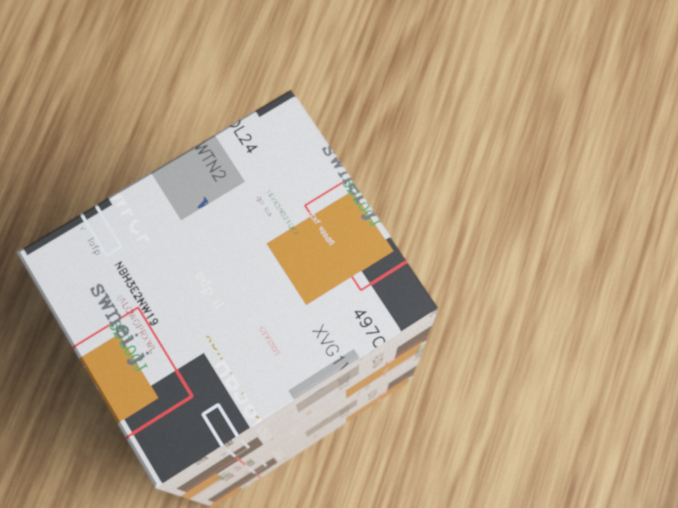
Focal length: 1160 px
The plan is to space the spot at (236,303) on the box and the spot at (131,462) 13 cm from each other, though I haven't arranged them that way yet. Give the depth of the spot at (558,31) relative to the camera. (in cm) ~43.7 cm.
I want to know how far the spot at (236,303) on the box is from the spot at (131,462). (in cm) ~13.8 cm.
